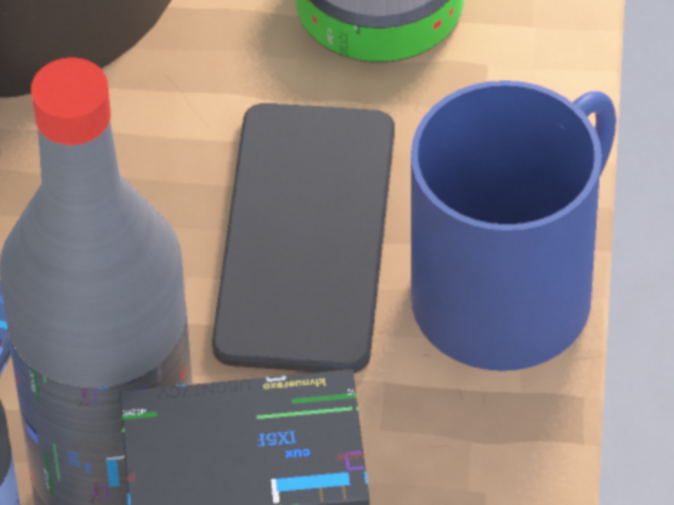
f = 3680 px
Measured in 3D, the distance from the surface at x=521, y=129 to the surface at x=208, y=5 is 0.22 metres.
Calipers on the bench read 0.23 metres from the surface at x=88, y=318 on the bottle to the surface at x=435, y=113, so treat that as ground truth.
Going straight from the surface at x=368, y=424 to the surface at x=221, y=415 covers 0.2 metres.
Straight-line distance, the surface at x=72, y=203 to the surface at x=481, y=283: 0.25 metres.
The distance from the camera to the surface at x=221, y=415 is 1.42 metres.
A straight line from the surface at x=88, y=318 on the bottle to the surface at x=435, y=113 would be 0.23 metres long.
